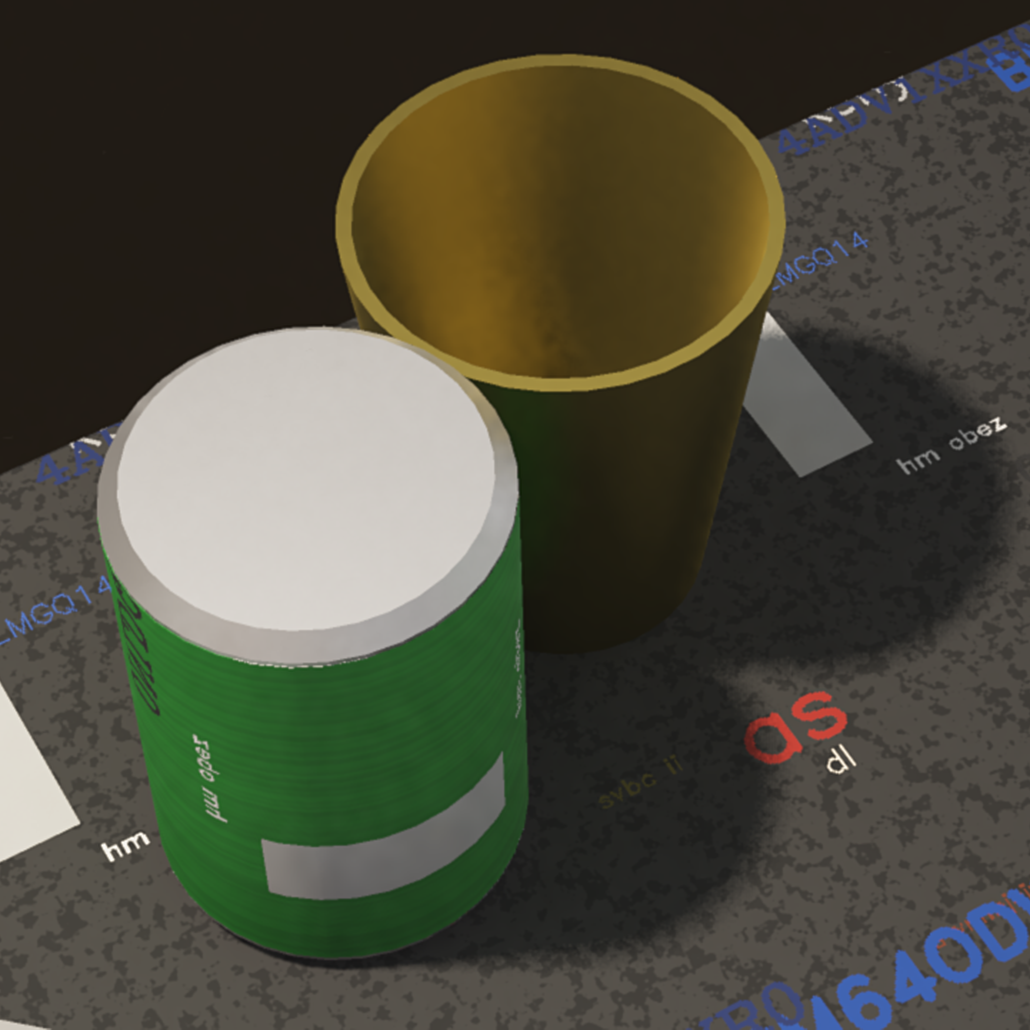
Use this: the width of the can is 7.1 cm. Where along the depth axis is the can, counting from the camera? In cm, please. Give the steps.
Real span = 7.1 cm (as stated)
Endpoints: (123, 649), (521, 637)
Apparent span = sqrt((521 - 123)^2 + (649 - 637)^2) = 398 px
Focal length: about 3330 px
Depth = focal length * real span / apparent span = 3330 * 7.1 / 398 = 59.4 cm
